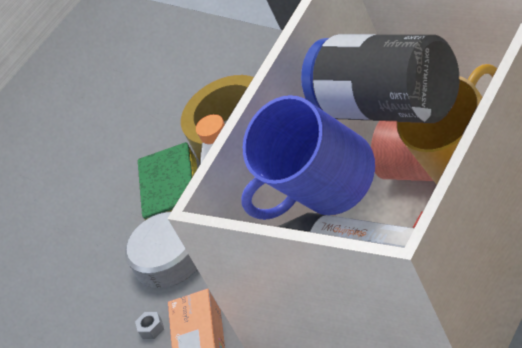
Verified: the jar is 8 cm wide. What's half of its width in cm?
4 cm

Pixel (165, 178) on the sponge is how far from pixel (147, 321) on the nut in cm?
18 cm

